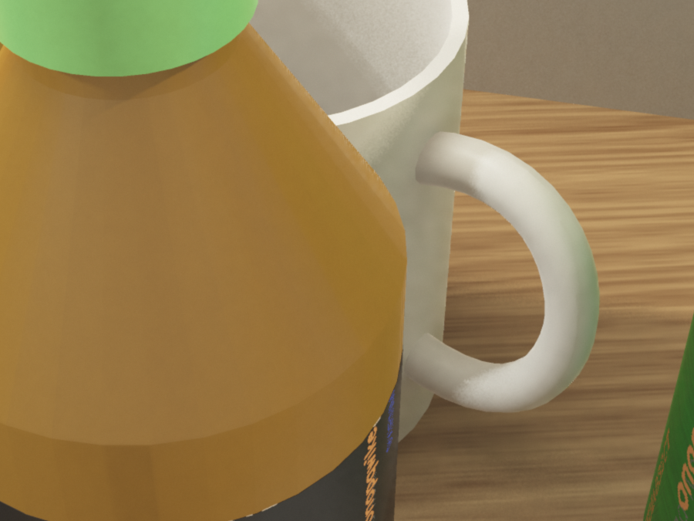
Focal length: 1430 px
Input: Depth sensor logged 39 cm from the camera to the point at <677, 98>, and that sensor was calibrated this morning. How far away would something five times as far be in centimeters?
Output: 195 cm.
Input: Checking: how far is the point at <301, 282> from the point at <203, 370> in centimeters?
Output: Approx. 1.5 cm.
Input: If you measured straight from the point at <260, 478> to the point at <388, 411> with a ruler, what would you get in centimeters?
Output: Approx. 2.5 cm.
